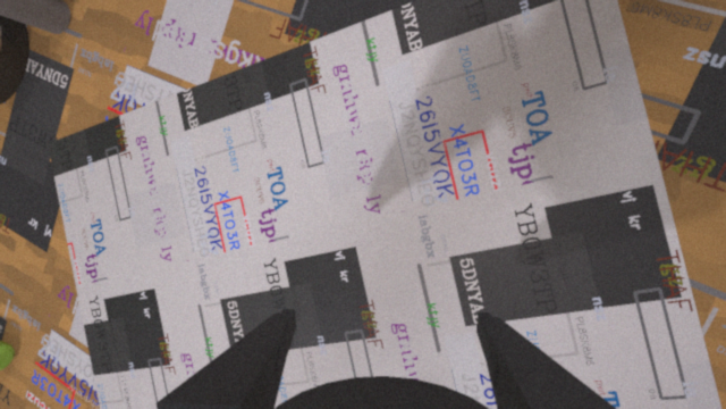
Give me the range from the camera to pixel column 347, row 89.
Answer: 0.189 m
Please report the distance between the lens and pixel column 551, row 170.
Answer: 0.164 m
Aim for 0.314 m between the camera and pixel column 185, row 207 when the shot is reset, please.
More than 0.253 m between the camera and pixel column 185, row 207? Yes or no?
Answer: no
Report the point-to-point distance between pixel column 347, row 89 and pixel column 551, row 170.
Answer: 0.093 m
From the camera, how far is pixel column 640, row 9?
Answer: 0.154 m
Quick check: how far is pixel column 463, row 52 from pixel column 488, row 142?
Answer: 0.038 m
